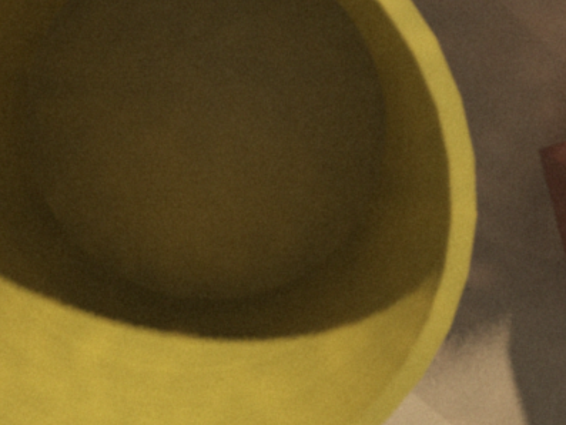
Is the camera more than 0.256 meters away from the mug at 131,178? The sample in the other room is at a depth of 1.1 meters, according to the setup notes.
no

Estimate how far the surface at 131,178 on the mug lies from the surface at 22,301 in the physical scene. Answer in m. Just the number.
0.041

